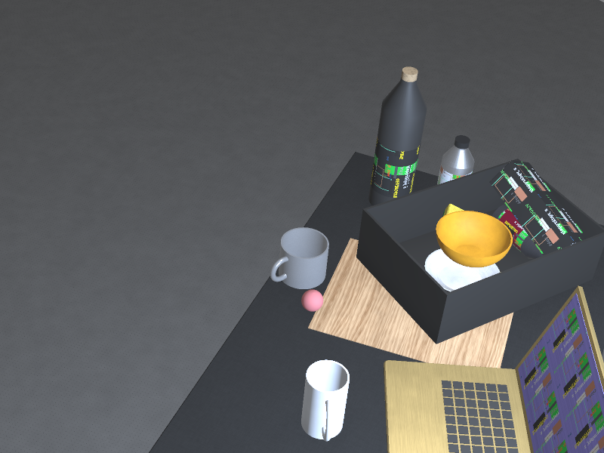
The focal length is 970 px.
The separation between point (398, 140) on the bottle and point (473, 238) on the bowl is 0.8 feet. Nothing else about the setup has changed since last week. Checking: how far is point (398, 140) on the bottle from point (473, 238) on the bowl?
0.8 feet.

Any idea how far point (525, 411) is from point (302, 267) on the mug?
Approximately 1.5 feet.

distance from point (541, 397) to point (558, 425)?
Approximately 0.3 feet.

